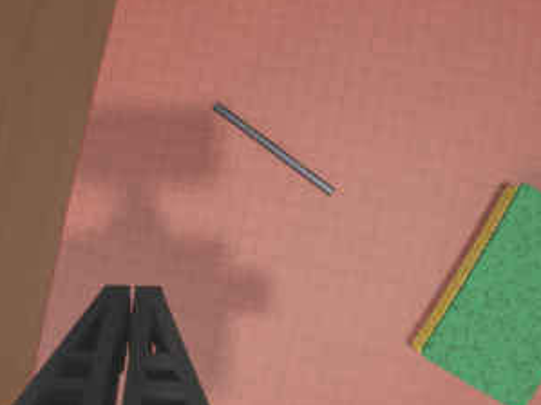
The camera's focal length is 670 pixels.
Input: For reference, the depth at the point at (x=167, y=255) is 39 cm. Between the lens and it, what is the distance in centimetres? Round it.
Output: Depth: 39 cm.
